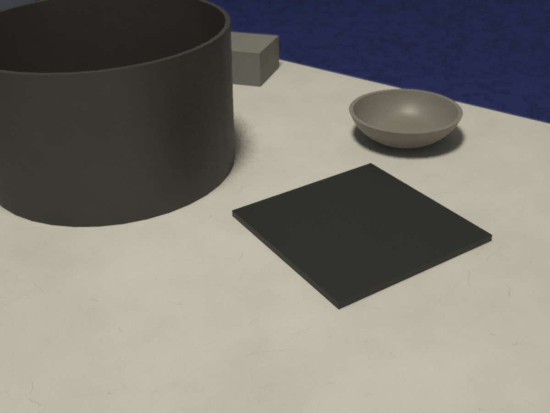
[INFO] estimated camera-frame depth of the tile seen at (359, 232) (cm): 39.3
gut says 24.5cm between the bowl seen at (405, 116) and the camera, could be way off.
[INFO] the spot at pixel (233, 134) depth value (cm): 47.2
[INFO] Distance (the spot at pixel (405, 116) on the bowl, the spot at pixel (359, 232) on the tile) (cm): 16.3
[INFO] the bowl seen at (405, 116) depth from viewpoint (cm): 52.5
